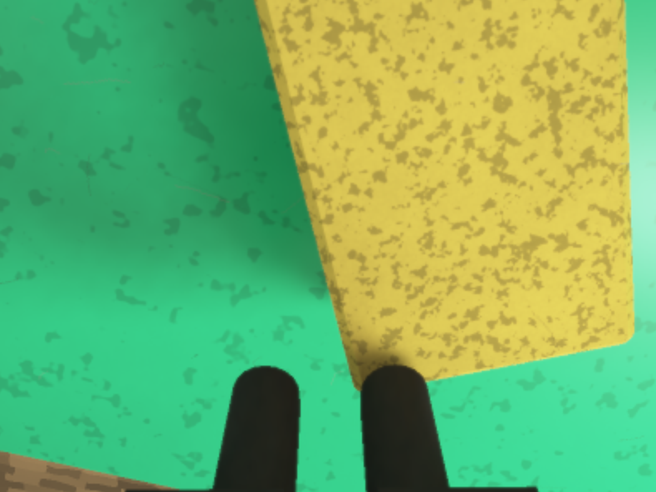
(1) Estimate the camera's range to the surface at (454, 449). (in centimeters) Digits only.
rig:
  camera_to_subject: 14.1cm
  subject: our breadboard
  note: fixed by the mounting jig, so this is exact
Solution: 19.6
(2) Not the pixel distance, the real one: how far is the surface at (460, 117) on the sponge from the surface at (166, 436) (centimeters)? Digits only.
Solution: 12.2
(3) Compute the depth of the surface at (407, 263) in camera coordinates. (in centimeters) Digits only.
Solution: 13.1
